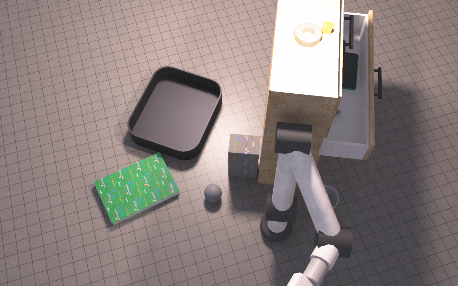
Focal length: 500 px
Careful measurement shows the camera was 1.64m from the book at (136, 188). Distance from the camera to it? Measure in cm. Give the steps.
Depth = 164.0 cm (your figure)
Answer: 164.0 cm
